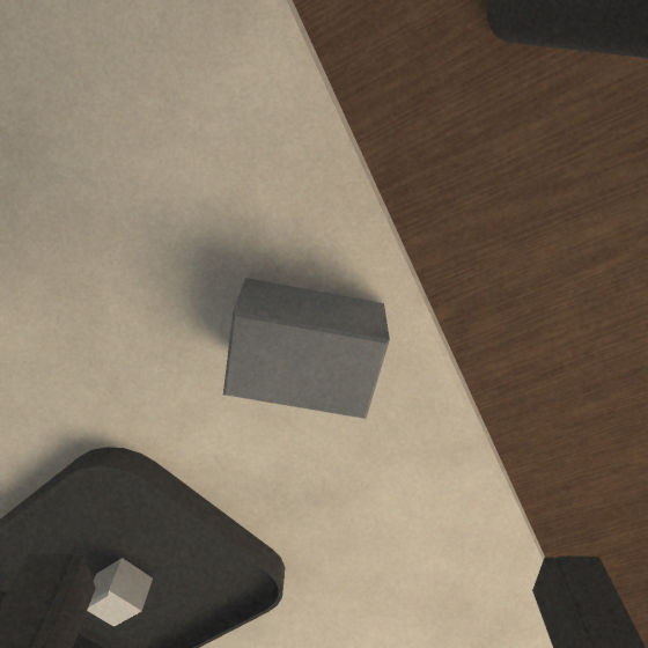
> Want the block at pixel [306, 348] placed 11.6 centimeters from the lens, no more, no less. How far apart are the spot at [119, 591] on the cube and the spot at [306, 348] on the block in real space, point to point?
15.6 centimeters
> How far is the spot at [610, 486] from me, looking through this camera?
121.3 centimeters
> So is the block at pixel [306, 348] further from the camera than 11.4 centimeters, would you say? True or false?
True
